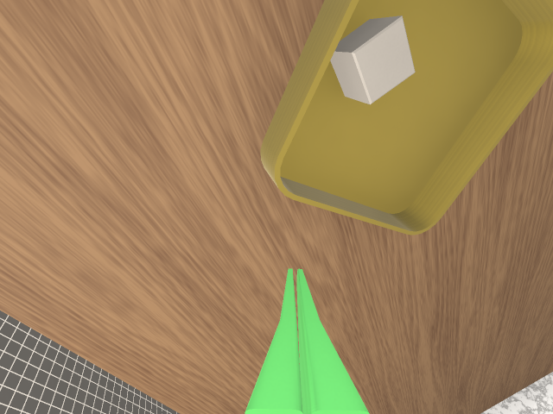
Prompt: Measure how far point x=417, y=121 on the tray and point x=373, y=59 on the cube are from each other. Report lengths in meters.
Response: 0.063 m

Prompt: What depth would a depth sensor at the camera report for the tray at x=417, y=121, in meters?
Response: 0.152 m

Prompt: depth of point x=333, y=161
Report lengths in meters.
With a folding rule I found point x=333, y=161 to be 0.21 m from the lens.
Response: 0.21 m

